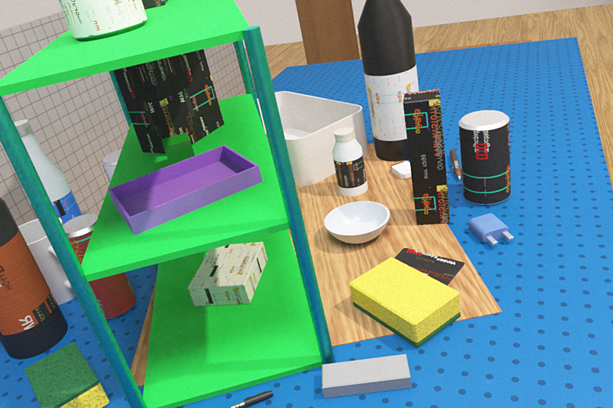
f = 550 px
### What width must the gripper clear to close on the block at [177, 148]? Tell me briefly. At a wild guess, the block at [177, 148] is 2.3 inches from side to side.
1.2 inches or so.

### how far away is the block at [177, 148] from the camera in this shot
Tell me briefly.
It's roughly 25.1 inches from the lens.

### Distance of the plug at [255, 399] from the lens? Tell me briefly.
That's 21.1 inches.

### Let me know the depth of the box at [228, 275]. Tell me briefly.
I'd say 26.8 inches.

